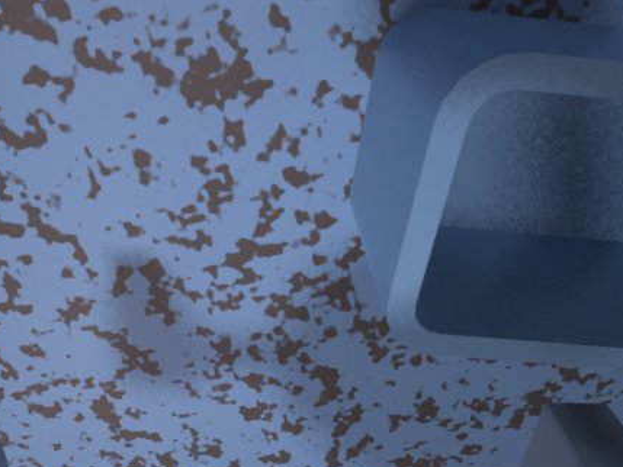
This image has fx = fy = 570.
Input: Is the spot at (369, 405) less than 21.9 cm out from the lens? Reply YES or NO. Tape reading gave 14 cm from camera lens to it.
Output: YES
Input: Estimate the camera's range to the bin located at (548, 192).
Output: 11.4 cm
